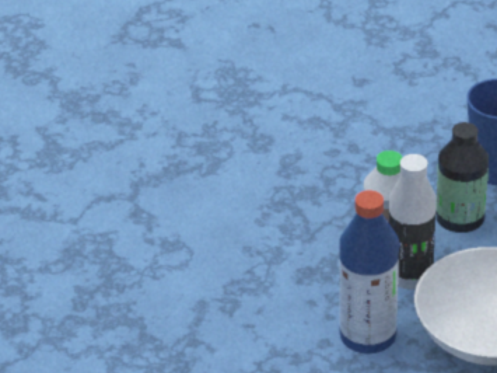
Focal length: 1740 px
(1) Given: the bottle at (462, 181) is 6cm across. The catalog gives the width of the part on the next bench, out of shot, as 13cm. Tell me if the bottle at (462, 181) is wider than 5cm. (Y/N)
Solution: Y
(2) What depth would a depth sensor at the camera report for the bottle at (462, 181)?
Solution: 213cm
